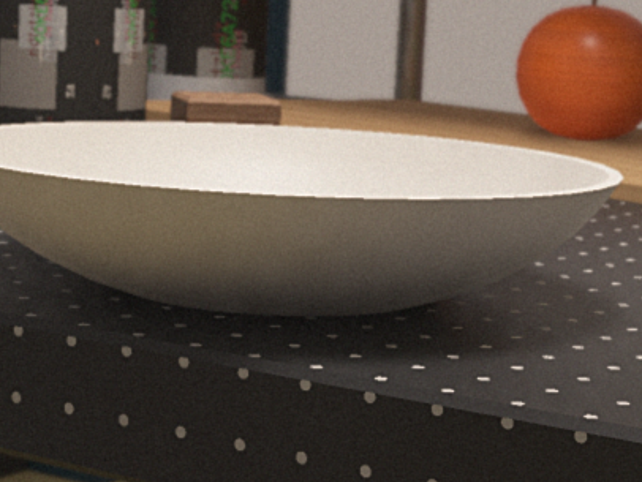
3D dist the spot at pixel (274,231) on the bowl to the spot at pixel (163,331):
4 centimeters.
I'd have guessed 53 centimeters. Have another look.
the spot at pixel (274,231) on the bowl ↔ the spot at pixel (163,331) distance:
4 centimeters.
